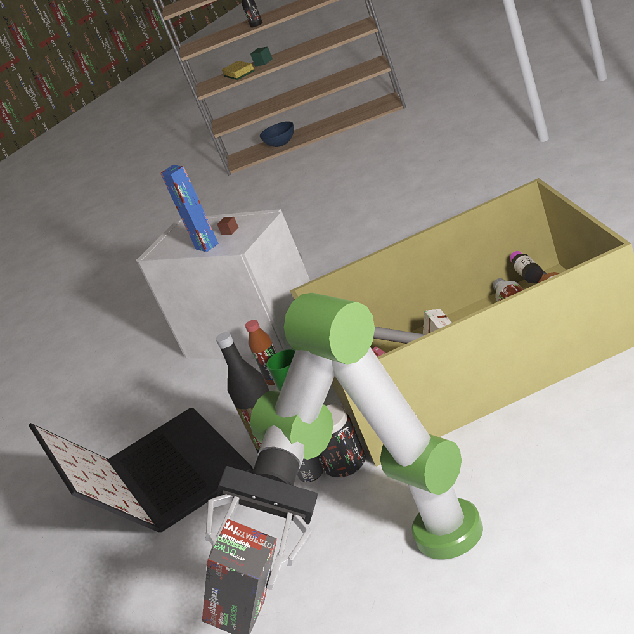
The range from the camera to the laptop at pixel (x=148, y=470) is 2.26 m.
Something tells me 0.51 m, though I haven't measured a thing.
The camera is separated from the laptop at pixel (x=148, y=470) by 2.26 m.
